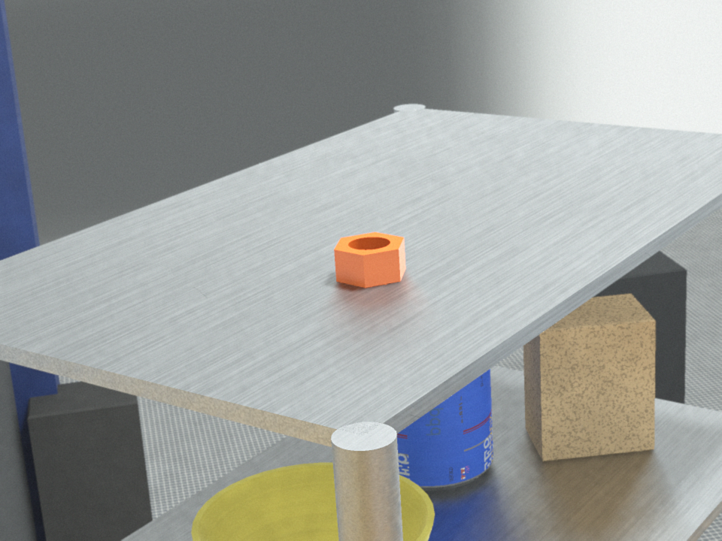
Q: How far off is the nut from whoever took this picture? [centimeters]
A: About 52.4 cm.
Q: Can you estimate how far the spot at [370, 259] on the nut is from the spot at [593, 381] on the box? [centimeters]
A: About 23.6 cm.
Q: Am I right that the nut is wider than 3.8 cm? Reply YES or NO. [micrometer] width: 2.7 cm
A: NO.
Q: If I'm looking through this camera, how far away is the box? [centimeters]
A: About 70.8 cm.
